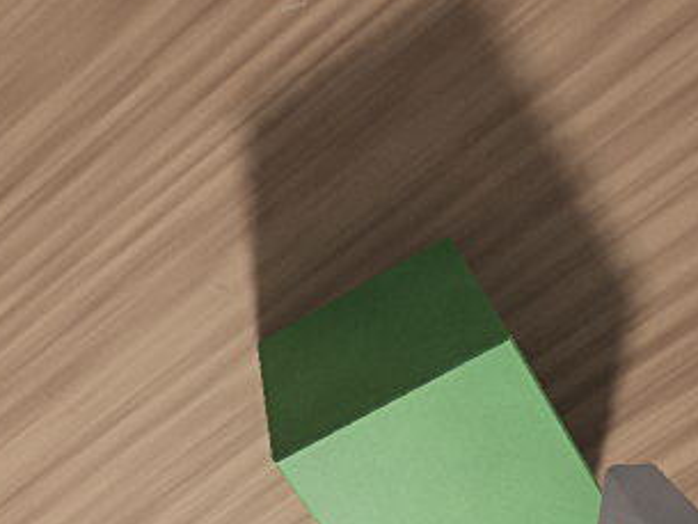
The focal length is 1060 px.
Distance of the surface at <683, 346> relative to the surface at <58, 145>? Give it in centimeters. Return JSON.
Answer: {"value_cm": 19.5}
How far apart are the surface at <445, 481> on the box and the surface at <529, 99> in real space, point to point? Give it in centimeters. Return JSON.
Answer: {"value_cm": 10.7}
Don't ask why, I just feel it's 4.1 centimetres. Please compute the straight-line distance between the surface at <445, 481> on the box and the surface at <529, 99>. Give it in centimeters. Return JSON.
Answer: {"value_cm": 10.7}
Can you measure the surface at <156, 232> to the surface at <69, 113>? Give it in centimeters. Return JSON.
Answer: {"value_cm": 4.2}
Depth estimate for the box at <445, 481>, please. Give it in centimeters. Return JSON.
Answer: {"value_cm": 26.9}
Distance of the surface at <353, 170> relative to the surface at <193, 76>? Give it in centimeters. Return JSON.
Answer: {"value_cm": 5.2}
